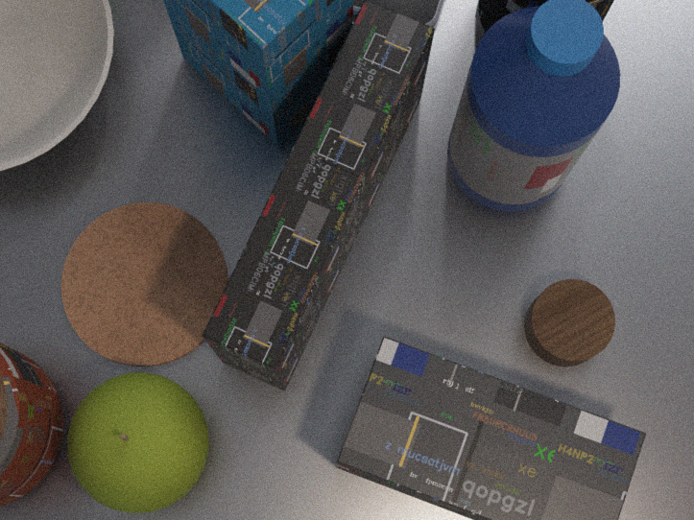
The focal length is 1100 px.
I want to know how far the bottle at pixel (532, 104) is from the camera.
48.8 centimeters
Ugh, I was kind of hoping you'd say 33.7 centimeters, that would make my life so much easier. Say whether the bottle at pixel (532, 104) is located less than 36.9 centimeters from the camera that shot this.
nope
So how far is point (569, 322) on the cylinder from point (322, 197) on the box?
15.3 centimeters
